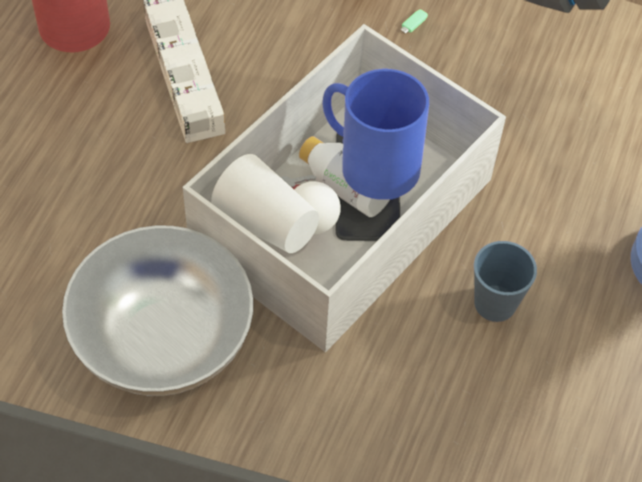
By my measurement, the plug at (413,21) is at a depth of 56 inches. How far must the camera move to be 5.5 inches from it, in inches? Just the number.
50.5
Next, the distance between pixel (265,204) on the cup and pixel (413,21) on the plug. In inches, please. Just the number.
14.4
